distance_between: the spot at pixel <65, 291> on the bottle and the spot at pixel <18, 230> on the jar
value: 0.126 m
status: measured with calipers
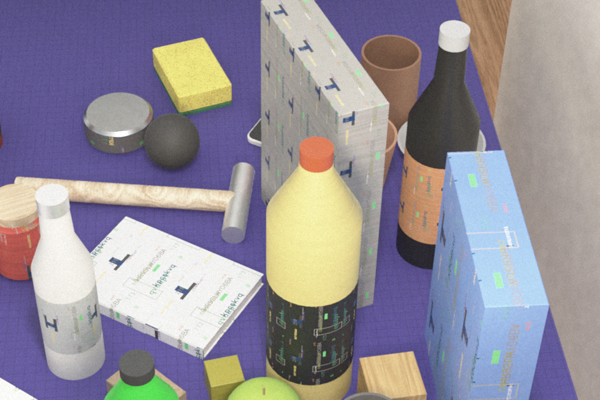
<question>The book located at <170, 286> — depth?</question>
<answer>1.084 m.</answer>
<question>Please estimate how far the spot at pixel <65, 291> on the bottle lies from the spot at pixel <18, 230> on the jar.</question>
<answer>0.126 m.</answer>
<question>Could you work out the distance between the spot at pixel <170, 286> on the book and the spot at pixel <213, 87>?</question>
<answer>0.252 m.</answer>
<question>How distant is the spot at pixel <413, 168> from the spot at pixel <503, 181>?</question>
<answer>0.157 m.</answer>
